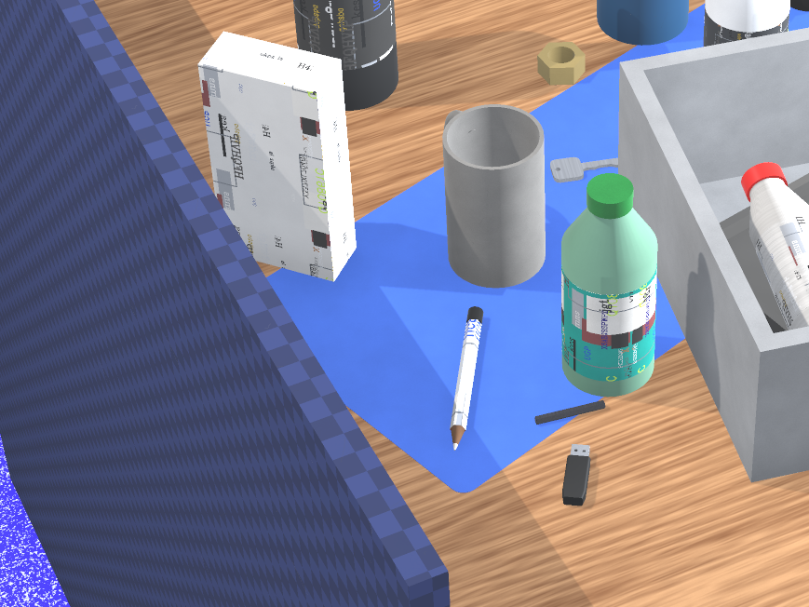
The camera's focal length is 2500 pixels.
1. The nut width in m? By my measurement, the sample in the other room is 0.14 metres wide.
0.04 metres
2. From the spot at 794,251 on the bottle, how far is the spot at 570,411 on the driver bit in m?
0.19 metres
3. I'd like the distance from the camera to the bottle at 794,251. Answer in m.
1.68 metres
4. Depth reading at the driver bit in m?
1.67 metres
